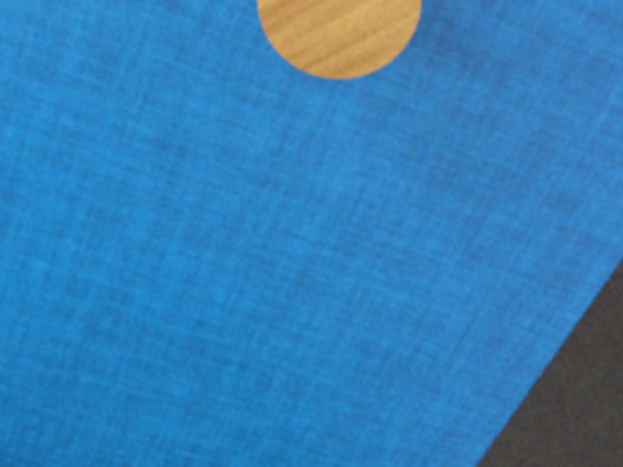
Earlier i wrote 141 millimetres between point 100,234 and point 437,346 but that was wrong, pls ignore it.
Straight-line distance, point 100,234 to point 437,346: 164 millimetres.
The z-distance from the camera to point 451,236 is 381 millimetres.
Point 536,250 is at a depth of 384 millimetres.
